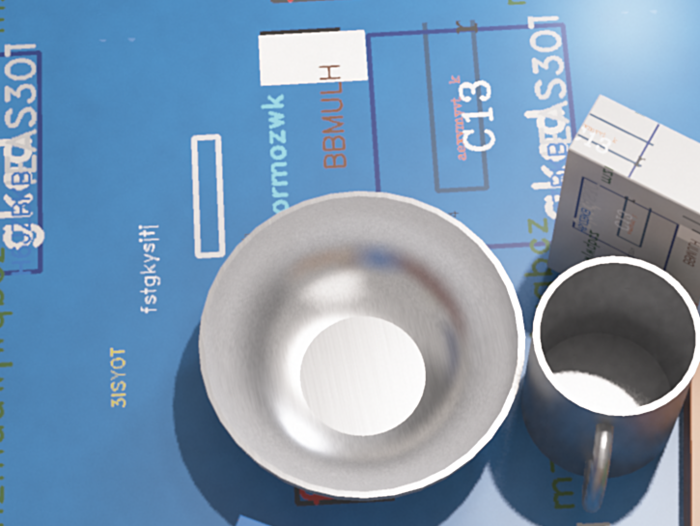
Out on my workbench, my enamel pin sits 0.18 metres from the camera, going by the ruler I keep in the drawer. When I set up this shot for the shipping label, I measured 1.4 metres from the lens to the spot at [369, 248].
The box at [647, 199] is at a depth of 1.27 metres.
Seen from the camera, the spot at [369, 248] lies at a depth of 1.4 metres.
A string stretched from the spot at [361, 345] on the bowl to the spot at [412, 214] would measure 0.09 metres.
